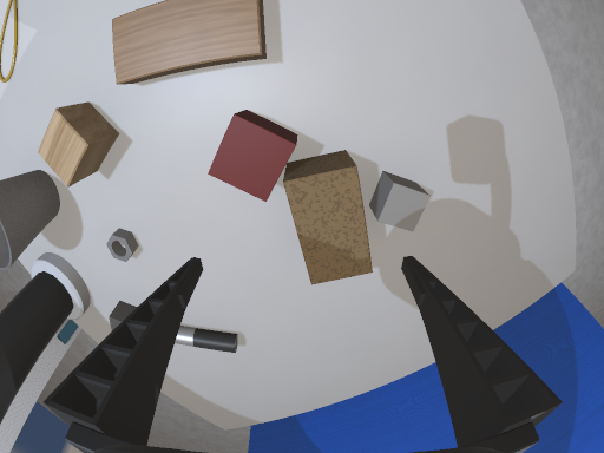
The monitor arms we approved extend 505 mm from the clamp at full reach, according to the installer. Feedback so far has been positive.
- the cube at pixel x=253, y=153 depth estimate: 163 mm
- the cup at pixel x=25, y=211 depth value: 163 mm
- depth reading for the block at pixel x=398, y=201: 188 mm
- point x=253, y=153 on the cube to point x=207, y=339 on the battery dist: 203 mm
